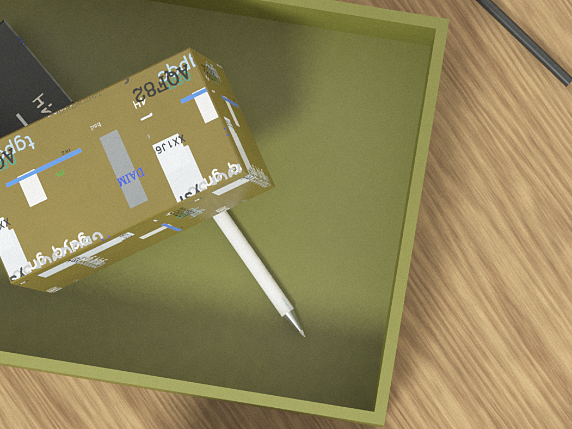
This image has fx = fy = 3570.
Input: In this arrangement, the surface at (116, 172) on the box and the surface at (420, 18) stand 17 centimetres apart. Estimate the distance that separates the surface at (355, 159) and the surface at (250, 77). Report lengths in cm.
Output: 7
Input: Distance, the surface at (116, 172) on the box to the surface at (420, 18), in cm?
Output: 17
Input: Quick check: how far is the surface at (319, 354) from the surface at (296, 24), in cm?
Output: 17
